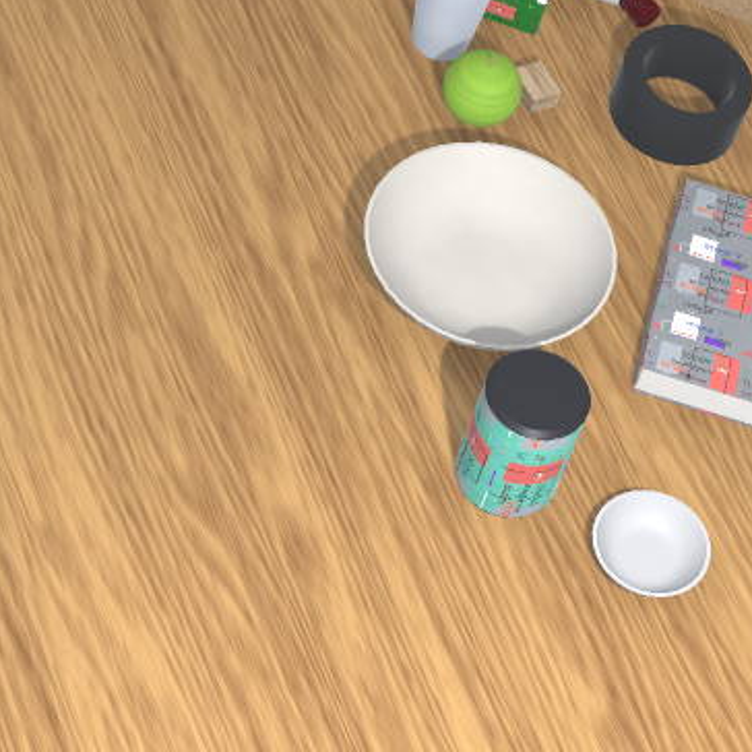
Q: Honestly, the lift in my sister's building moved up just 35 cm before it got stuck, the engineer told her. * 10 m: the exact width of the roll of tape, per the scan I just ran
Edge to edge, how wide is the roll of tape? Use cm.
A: That 10 m doesn't fit this picture. I'd estimate 10 cm.
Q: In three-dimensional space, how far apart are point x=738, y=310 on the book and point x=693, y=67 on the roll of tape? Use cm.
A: About 25 cm, straight-line.
